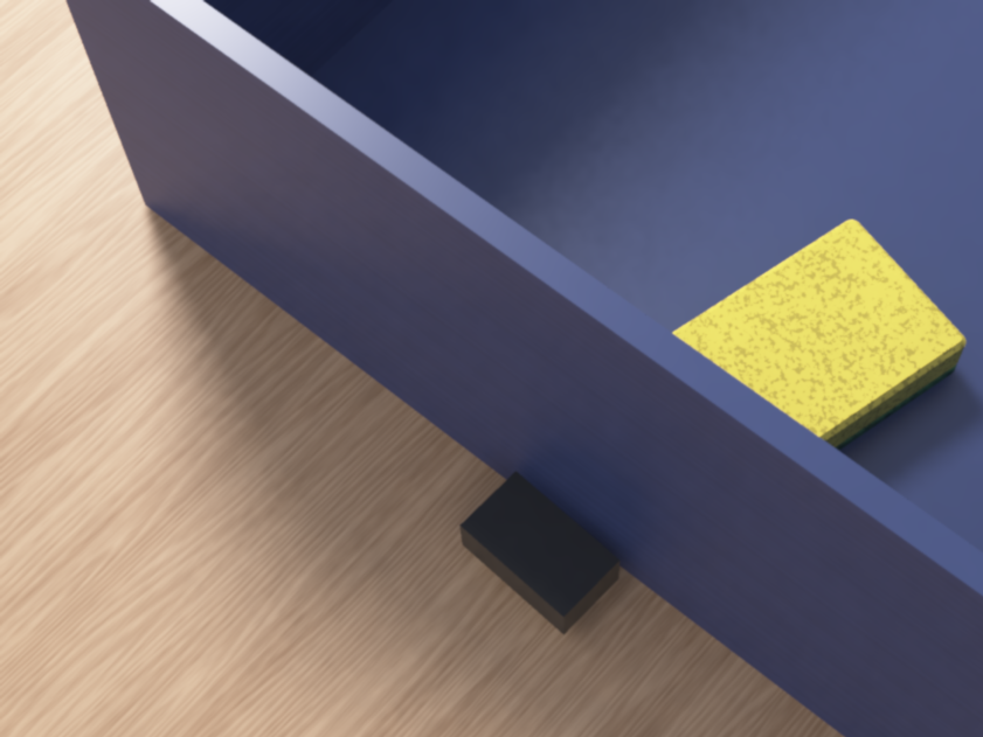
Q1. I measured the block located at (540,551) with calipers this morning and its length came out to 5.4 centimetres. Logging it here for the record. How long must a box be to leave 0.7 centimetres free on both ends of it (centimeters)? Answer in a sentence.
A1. That would be 6.8 centimetres.

